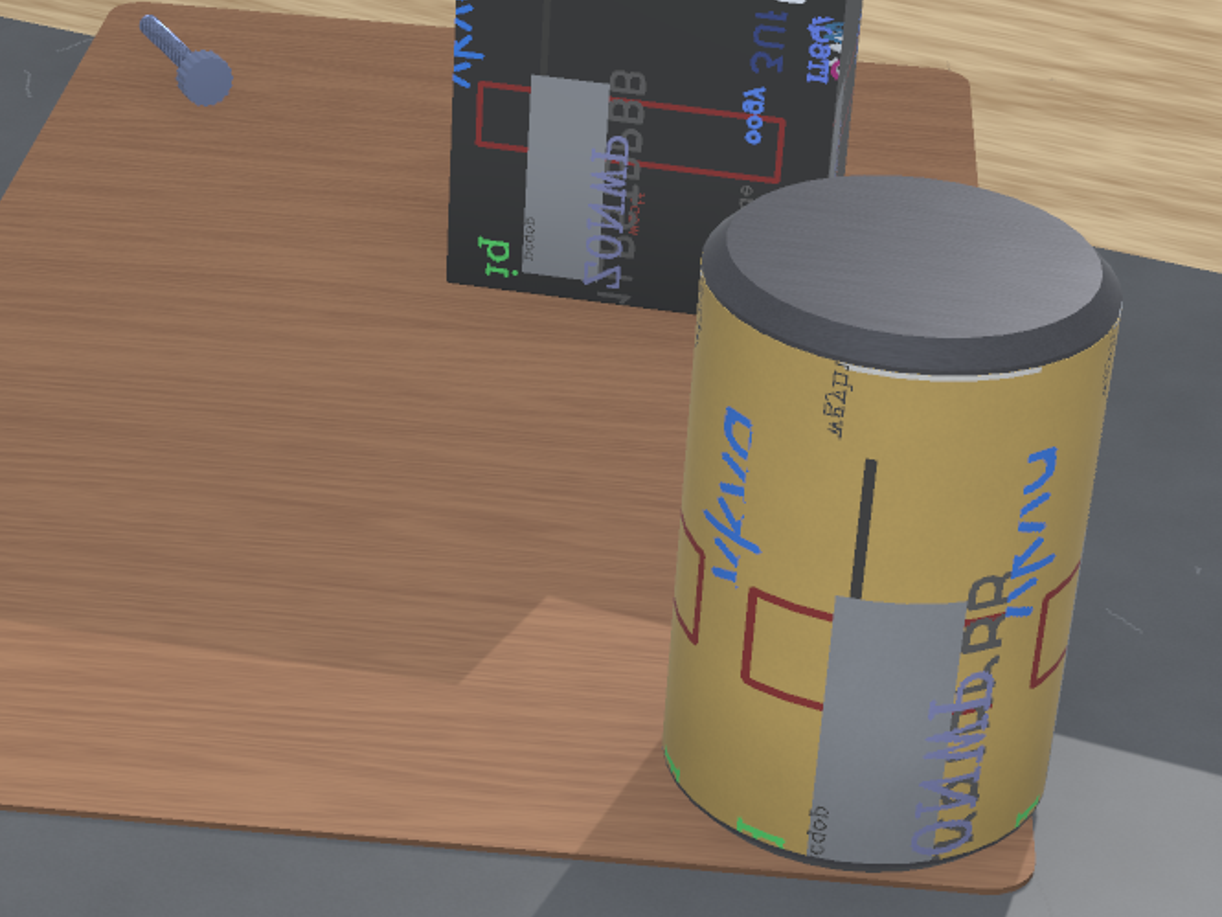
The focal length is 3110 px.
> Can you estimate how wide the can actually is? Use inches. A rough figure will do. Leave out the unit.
3
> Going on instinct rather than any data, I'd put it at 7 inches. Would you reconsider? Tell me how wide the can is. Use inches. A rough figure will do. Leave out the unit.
3
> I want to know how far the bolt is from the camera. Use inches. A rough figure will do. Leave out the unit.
33
